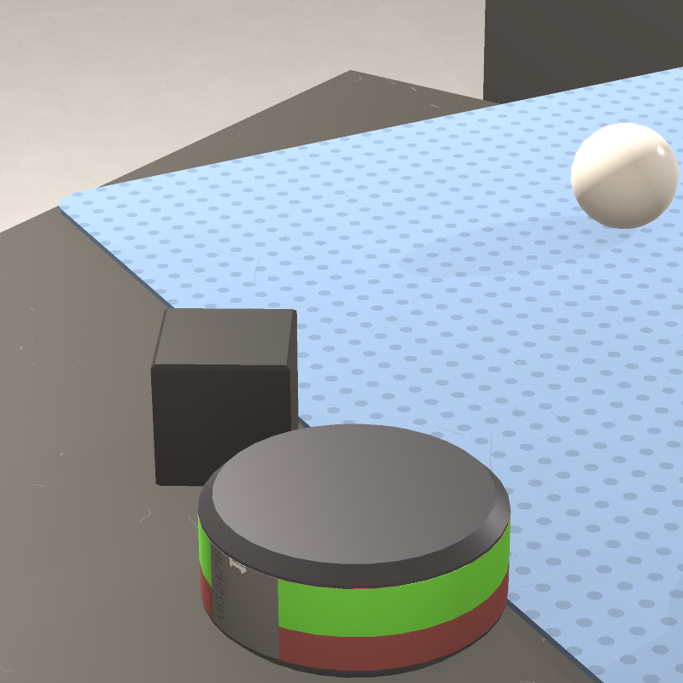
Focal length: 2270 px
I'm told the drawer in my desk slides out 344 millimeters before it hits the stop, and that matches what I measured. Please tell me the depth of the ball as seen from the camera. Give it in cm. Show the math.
True size ≈ 3.9 cm
Edge pixels: (571, 175), (678, 175)
Size in pixels = 678 − 571 = 107 px
Depth = focal length × true size ÷ size in pixels = 2270 × 3.9 ÷ 107 = 82.7 cm
